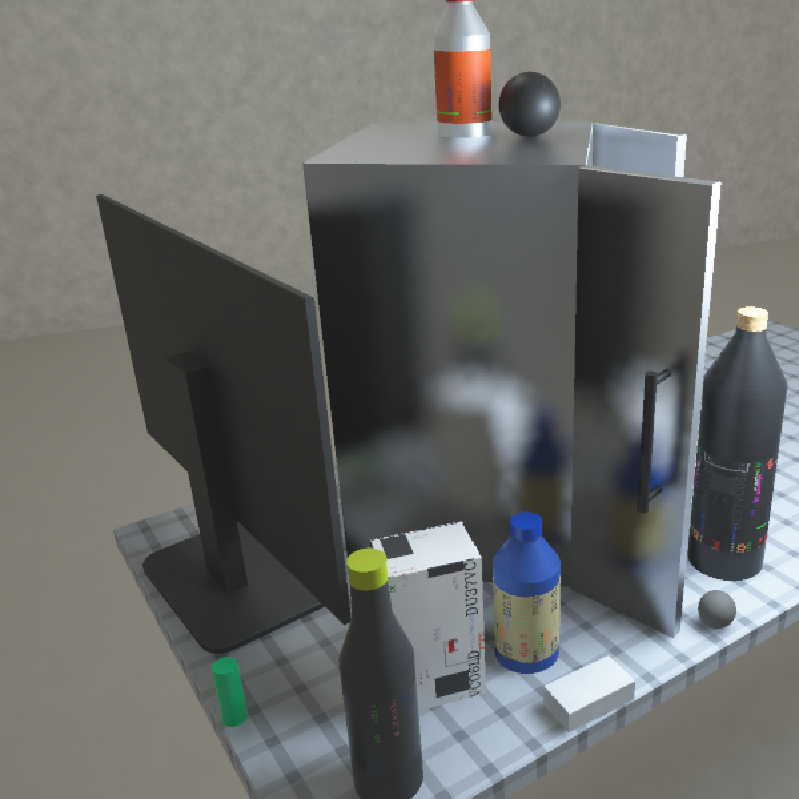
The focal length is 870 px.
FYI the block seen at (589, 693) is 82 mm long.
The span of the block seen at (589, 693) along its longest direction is 82 mm.
